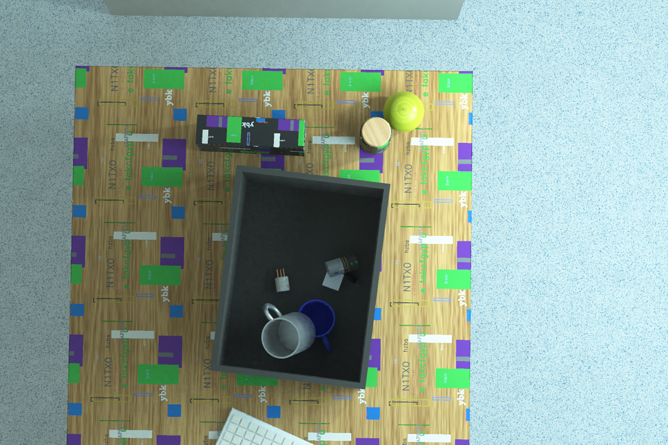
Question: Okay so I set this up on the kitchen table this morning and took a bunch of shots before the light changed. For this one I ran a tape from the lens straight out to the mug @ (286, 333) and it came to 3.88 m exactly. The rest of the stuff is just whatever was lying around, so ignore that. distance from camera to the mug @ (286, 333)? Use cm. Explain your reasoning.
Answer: Distance = 388.0 cm (given)
So the depth is 388.0 cm.
